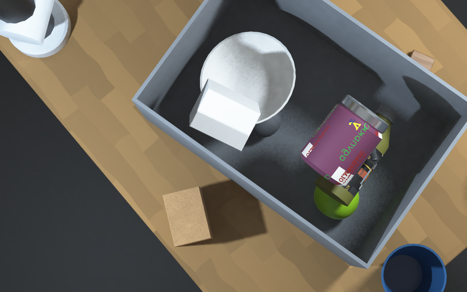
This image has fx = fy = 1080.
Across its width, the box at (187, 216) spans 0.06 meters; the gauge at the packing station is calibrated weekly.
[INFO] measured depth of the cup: 1.75 meters
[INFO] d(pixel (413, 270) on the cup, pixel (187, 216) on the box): 0.39 meters
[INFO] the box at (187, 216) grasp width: 0.06 meters
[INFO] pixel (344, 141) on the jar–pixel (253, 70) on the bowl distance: 0.25 meters
